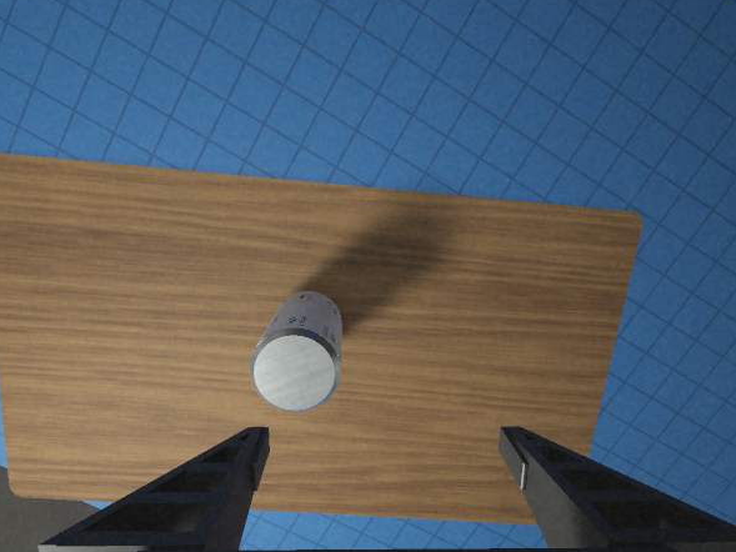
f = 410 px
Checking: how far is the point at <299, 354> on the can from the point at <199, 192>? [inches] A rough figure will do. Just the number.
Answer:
8
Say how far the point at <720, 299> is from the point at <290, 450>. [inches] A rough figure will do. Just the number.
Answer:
19
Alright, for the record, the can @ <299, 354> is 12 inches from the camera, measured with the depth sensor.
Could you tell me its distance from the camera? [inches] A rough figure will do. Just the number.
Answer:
12
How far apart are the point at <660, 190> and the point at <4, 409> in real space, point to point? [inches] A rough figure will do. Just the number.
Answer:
28
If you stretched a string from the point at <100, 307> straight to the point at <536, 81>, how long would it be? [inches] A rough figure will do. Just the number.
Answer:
19
